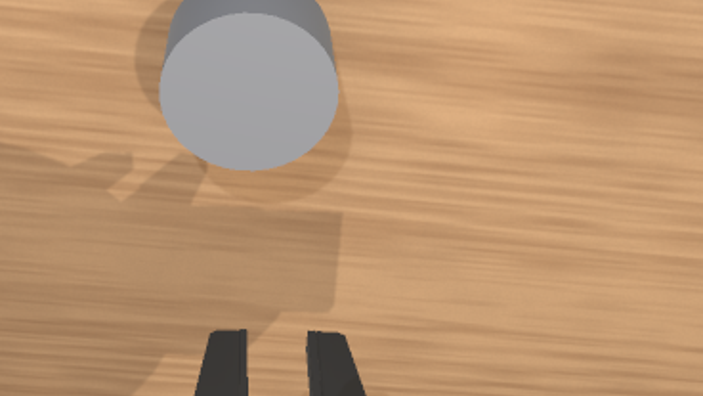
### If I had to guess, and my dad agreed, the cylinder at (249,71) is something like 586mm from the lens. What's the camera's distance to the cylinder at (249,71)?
~196mm

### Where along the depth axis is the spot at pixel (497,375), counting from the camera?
~285mm

